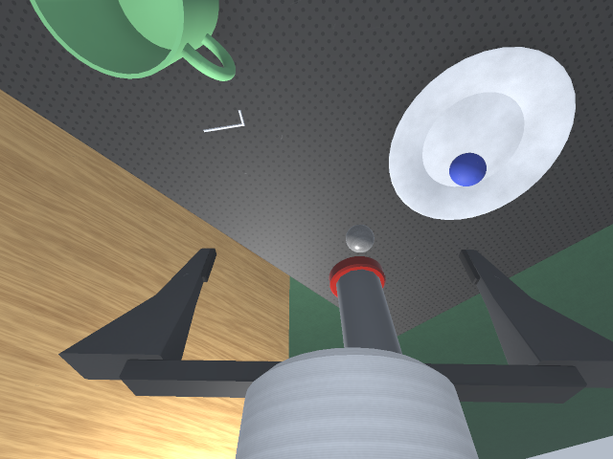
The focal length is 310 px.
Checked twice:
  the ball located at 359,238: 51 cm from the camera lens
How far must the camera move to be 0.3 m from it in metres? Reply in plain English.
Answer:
That comes to 0.21 m.
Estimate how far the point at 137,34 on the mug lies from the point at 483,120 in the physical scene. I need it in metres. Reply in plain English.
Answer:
It comes to 0.456 m.
